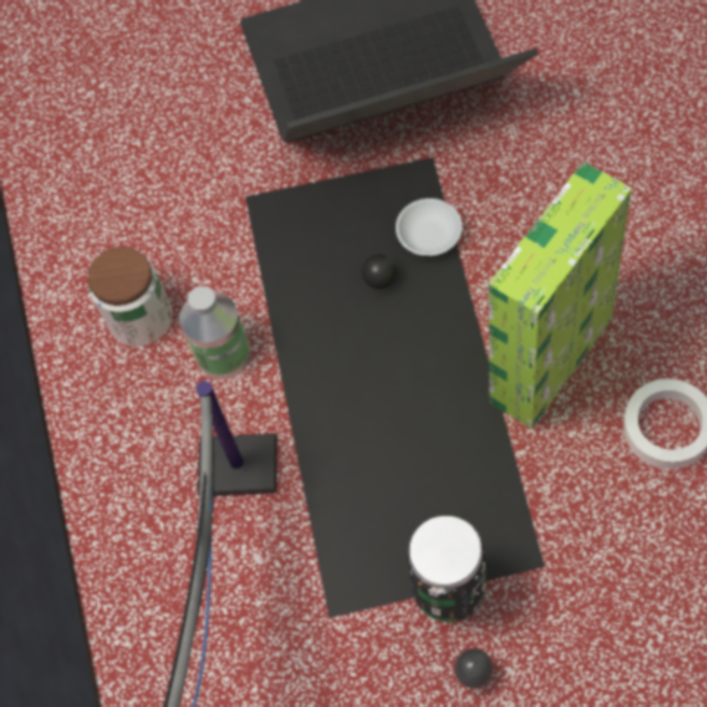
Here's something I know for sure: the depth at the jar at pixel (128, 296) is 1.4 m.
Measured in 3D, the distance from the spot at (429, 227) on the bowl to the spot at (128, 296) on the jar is 0.3 m.
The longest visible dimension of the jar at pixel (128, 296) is 0.1 m.
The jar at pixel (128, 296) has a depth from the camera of 1.4 m.
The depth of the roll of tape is 1.4 m.
